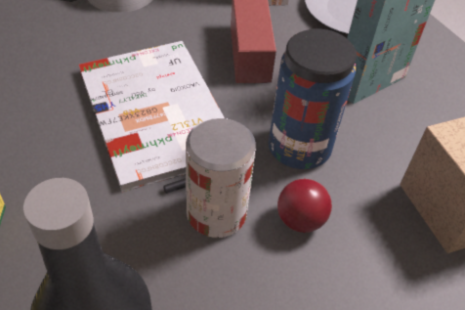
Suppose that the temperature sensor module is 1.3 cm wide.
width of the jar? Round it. 7 cm
